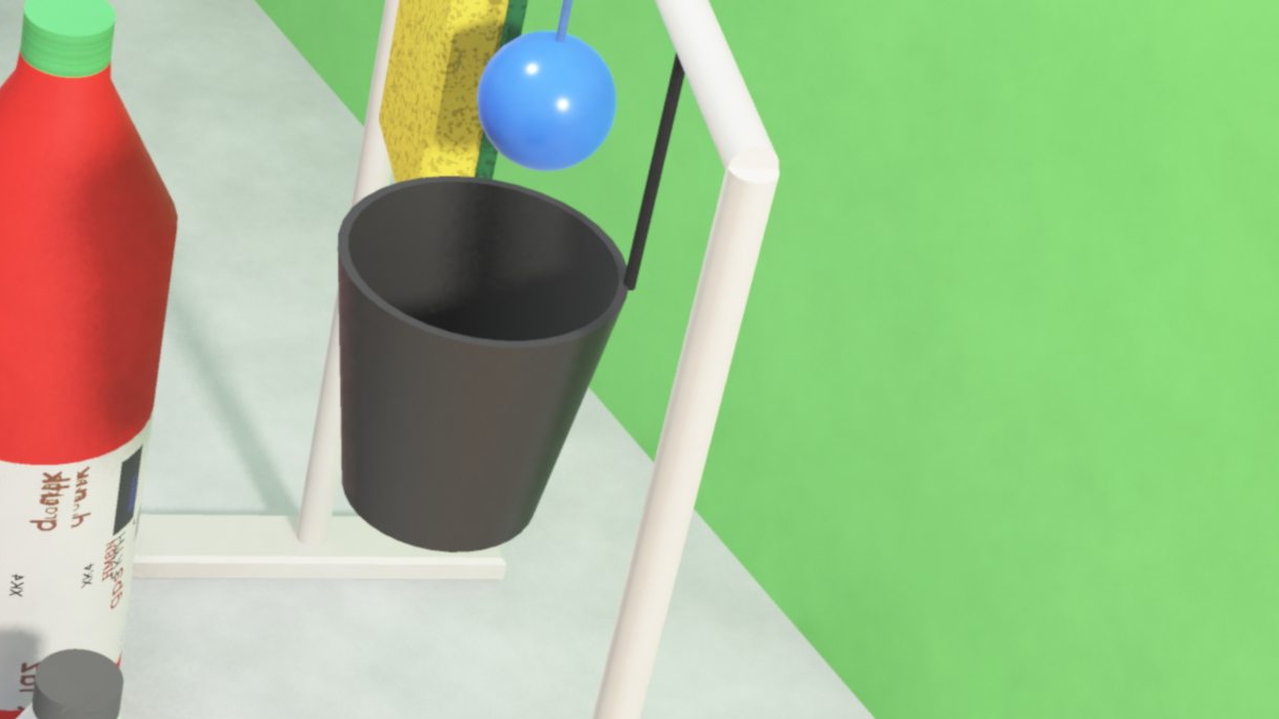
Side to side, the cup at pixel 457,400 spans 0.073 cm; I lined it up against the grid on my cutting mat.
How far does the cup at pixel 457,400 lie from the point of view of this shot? Depth: 0.934 meters.
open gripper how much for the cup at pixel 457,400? That 0.073 cm doesn't fit this picture. I'd estimate 0.073 meters.
